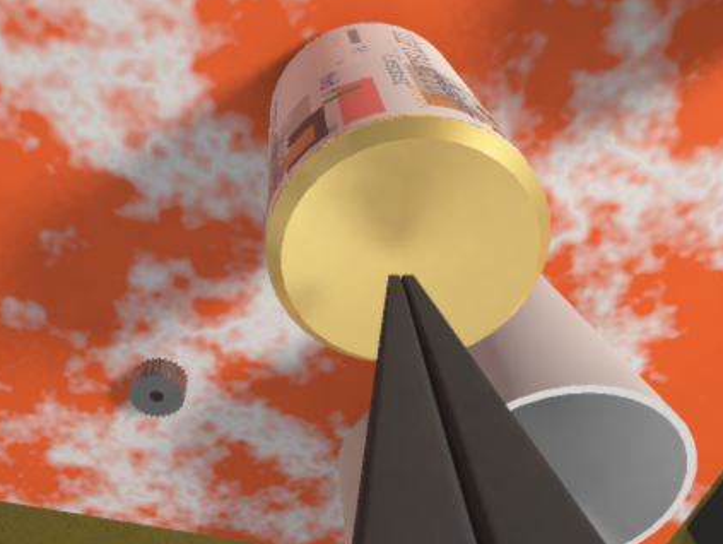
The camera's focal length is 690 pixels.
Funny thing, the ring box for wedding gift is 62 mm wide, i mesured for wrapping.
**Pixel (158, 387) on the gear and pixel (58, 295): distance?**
62 mm

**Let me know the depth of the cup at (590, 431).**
296 mm

